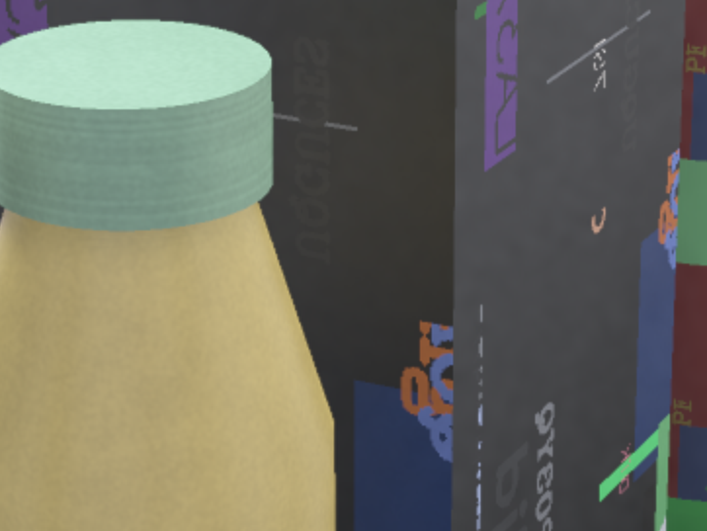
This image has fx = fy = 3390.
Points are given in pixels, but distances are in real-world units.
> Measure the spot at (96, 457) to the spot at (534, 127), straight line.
roughly 0.089 m
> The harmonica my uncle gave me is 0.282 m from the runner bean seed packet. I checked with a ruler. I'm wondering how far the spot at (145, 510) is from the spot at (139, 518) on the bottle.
roughly 0.001 m
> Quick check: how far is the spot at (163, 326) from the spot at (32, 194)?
roughly 0.019 m
